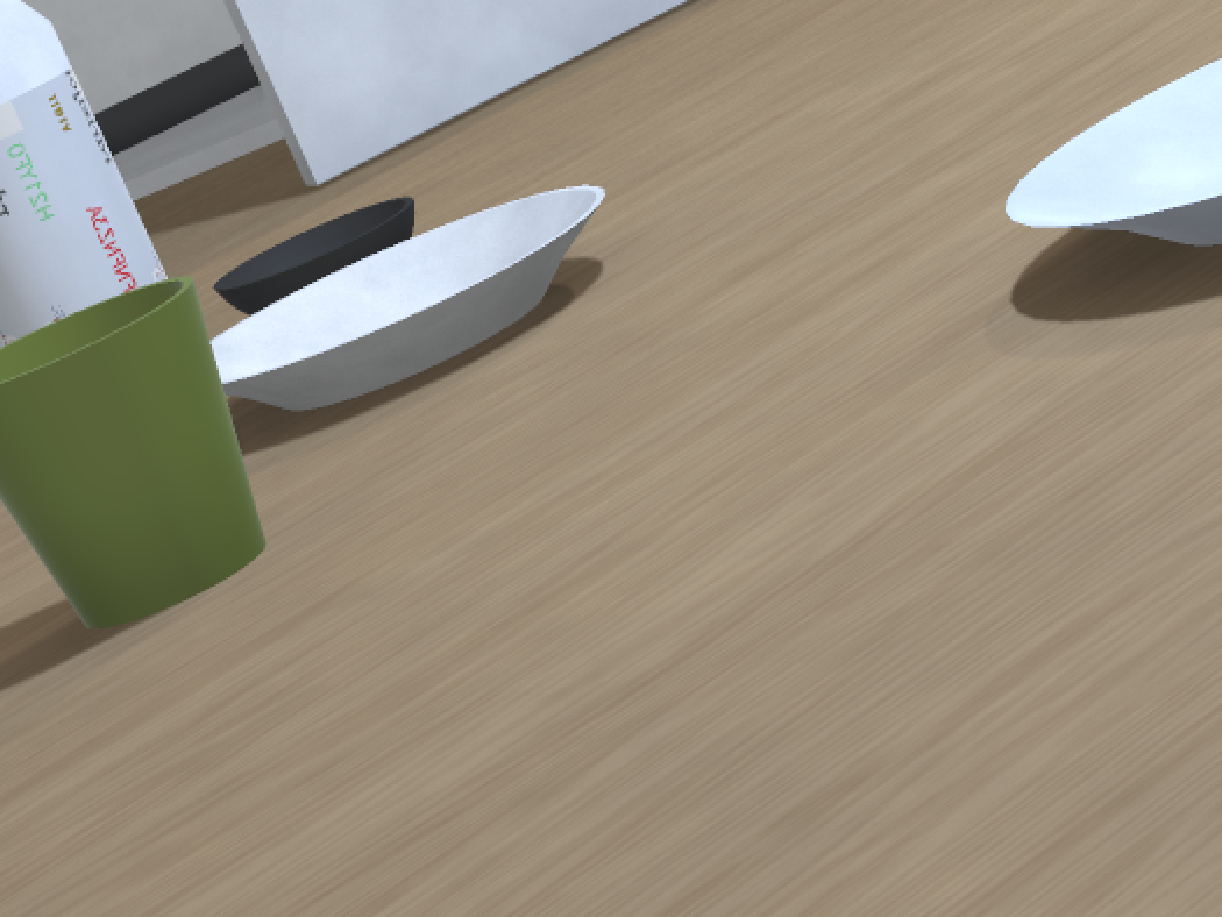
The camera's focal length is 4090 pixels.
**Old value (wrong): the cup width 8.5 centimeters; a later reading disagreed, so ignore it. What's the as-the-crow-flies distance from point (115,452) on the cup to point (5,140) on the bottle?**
Straight line: 45.7 centimeters.

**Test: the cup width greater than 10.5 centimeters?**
no

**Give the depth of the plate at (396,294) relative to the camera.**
It's 138.2 centimeters away.

